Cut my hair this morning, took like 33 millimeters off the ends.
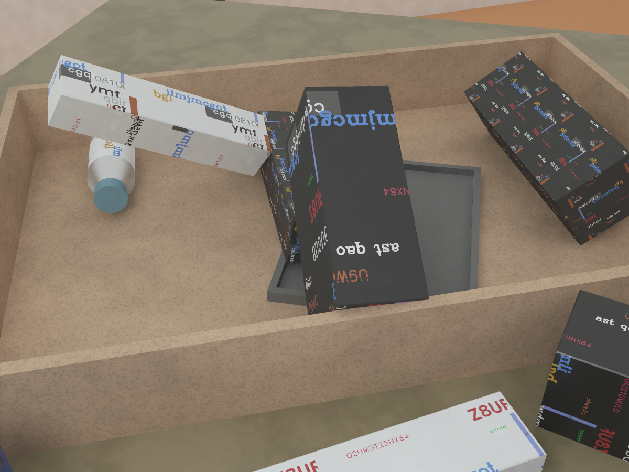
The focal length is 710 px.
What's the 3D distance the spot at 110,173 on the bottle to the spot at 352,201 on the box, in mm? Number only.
279
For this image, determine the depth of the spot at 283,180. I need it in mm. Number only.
617
